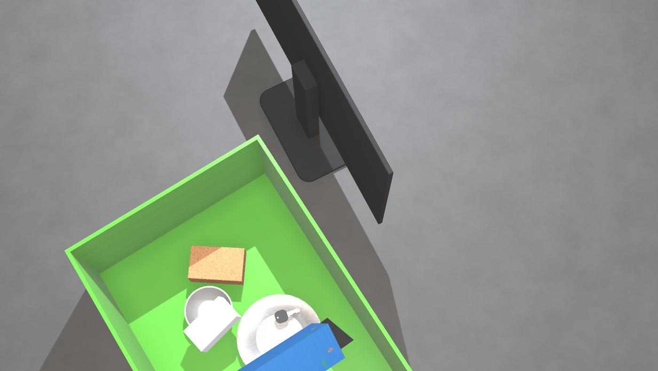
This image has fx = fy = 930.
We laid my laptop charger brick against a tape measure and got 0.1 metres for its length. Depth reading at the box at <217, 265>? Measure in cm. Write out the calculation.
Actual size ≈ 10.8 cm
Endpoints: (189, 263), (244, 266)
Size in pixels = √((244 − 189)² + (266 − 263)²) = 55 px
Distance from the camera = focal length × actual size / size in pixels = 930 × 10.8 / 55 = 182.6 cm
